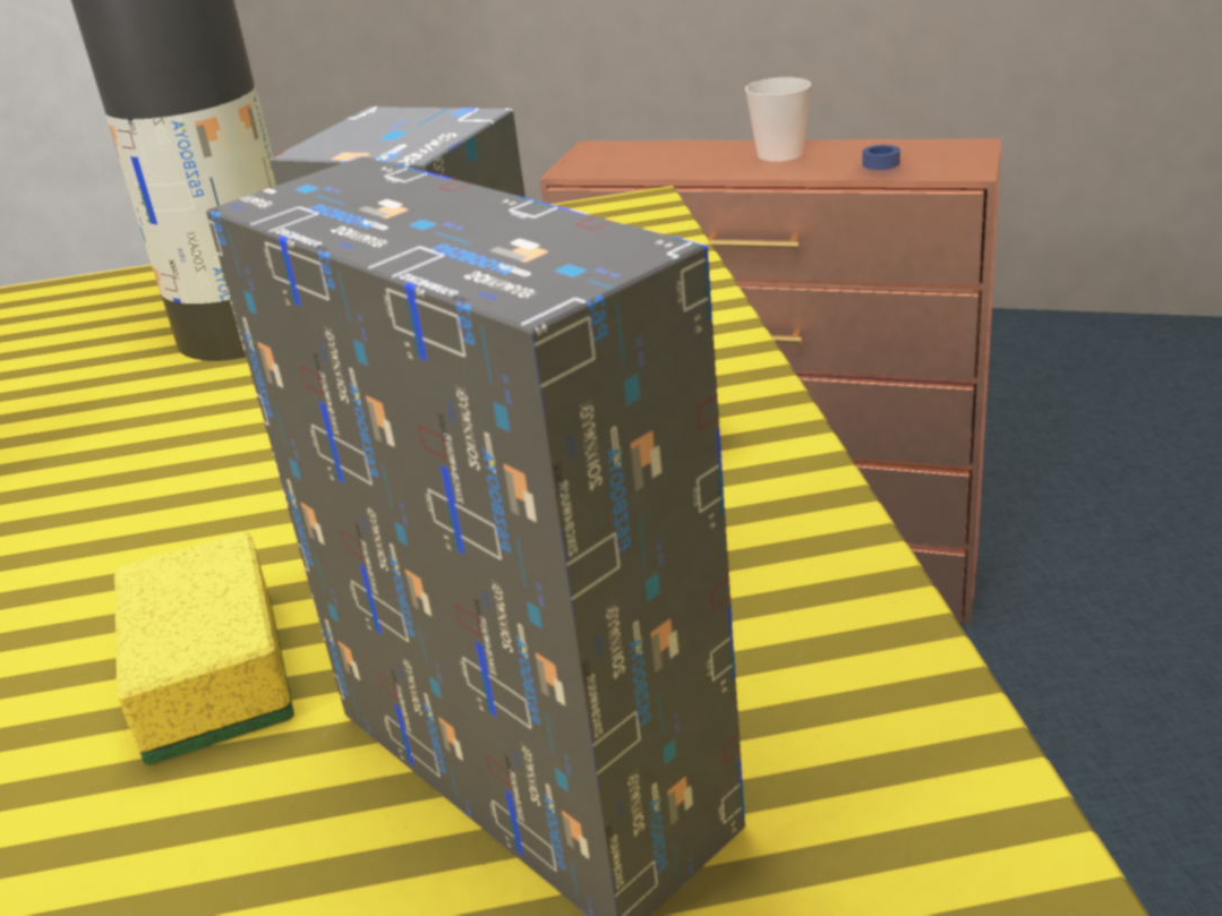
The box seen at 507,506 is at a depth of 30.1 centimeters.
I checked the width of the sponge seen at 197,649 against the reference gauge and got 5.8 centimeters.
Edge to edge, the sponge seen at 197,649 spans 5.8 centimeters.
